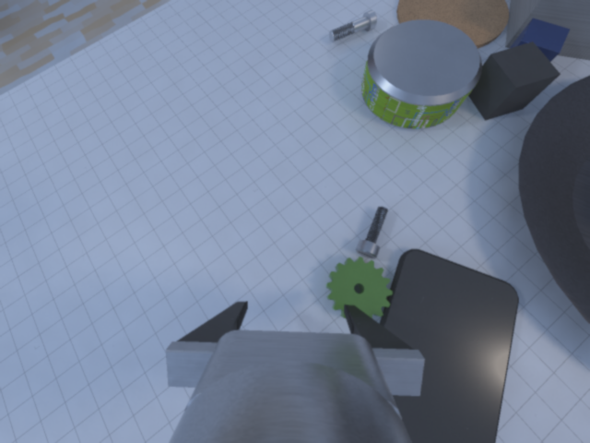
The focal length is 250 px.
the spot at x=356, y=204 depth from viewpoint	196 millimetres
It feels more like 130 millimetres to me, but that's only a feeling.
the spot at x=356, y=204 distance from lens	196 millimetres
